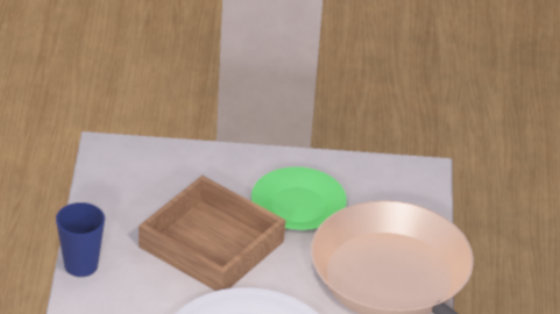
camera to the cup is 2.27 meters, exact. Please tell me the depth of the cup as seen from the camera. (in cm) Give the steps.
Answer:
Depth = 227.0 cm (from the question)
Answer: 227.0 cm
